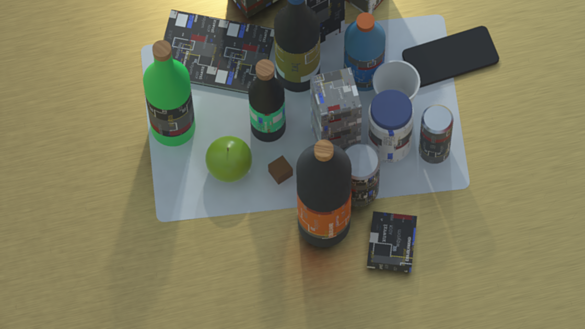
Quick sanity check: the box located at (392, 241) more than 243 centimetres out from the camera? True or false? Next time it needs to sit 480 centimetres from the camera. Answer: true
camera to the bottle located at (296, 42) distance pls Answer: 377 centimetres
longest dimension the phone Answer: 14 centimetres
